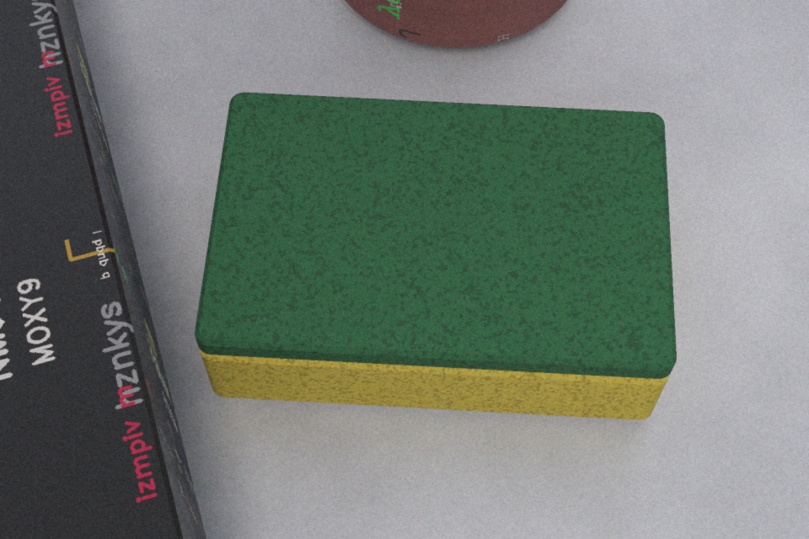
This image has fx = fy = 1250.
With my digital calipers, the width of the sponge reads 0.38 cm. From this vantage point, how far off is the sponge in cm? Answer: 25.2 cm.
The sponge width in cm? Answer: I think there's been a mix-up: it looks like 6.6 cm, not 0.38 cm.
